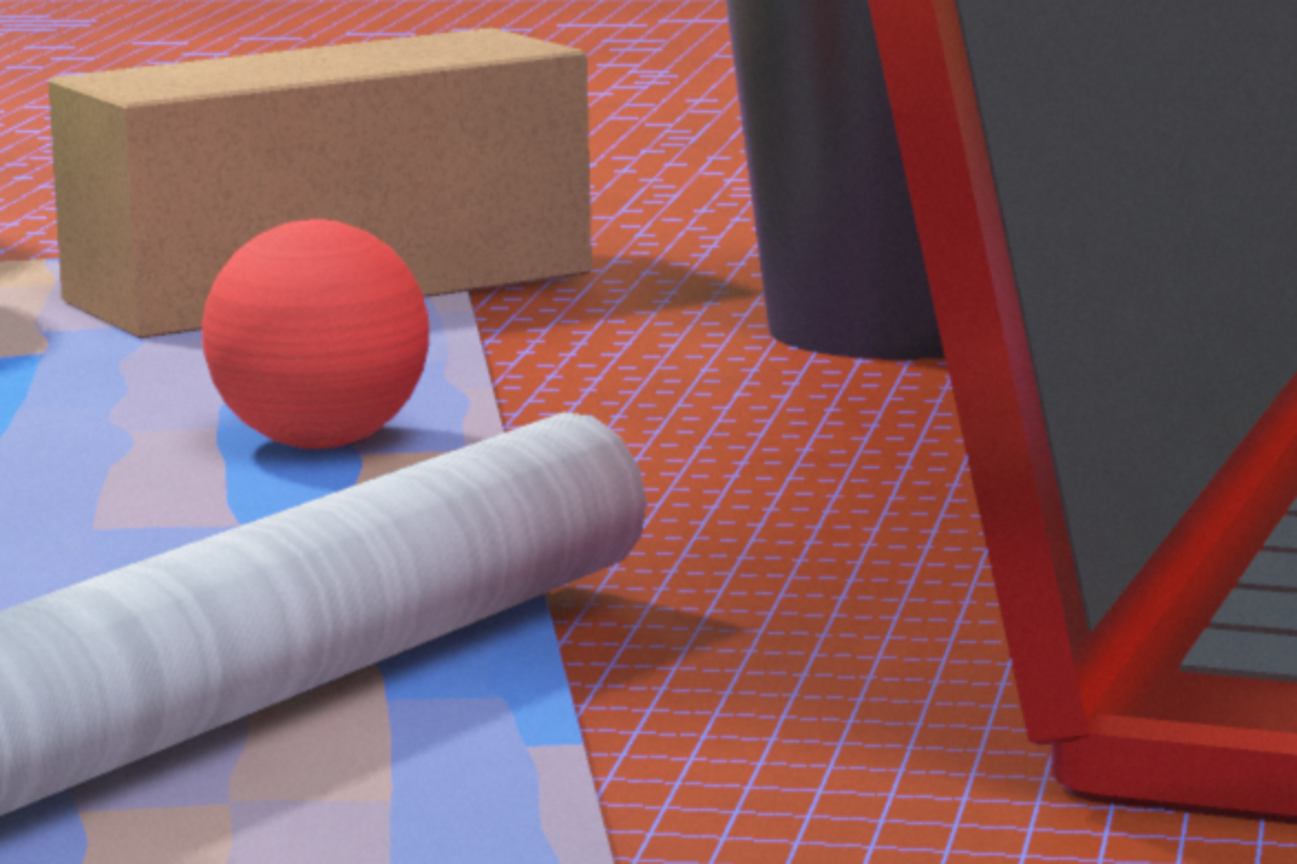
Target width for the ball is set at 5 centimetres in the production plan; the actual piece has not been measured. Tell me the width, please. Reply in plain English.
Maybe 3.9 centimetres.
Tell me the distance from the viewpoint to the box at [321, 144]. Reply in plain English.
Depth: 74.5 centimetres.
